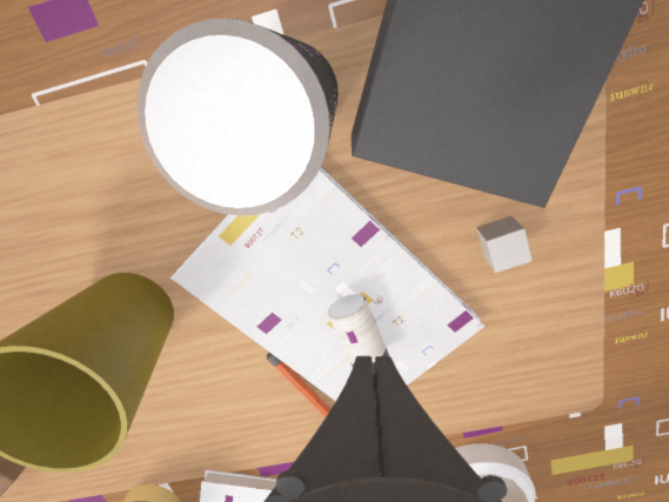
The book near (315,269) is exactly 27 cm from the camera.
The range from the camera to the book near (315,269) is 27 cm.
